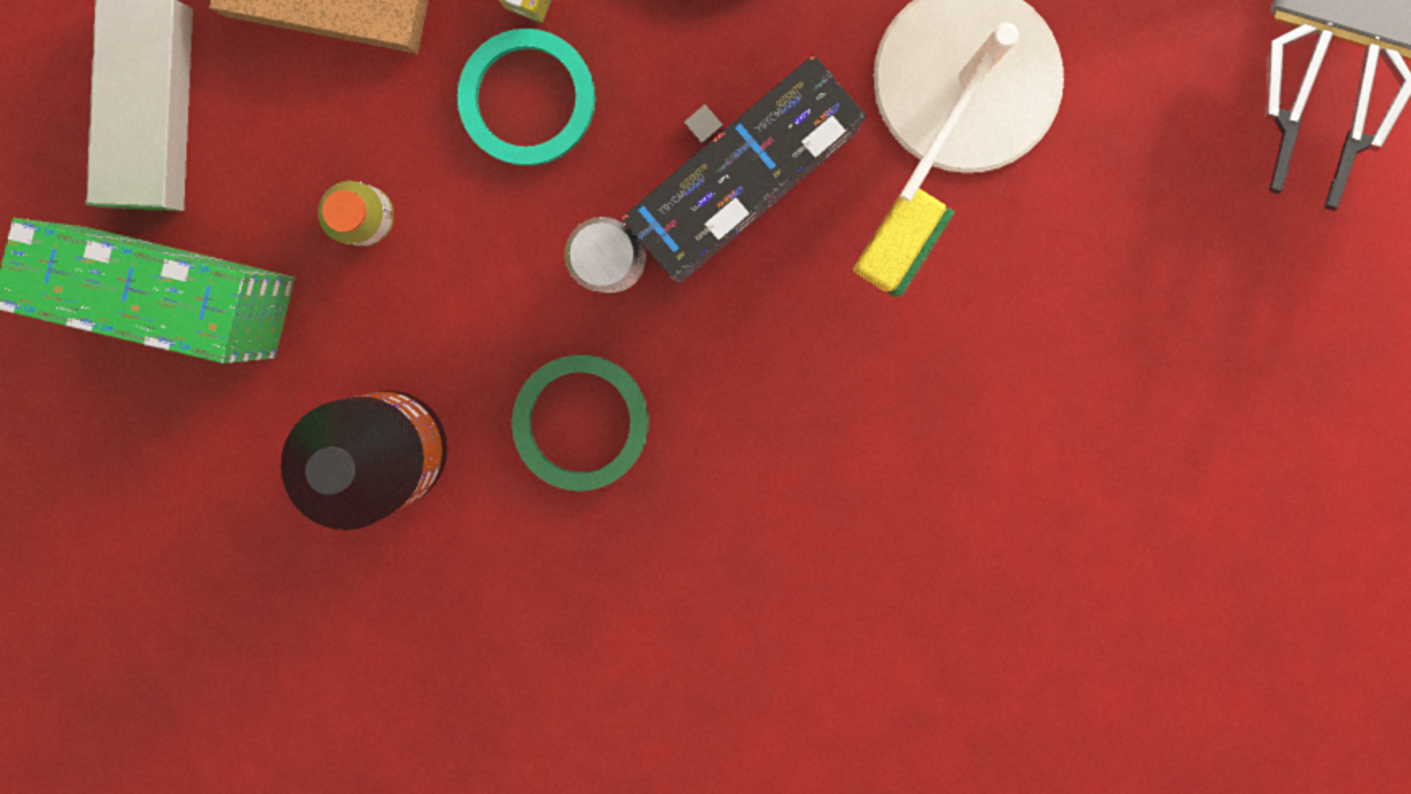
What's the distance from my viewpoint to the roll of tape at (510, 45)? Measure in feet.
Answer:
7.2 ft.
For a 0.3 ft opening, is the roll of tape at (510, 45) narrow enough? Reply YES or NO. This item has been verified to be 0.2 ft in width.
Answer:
YES.
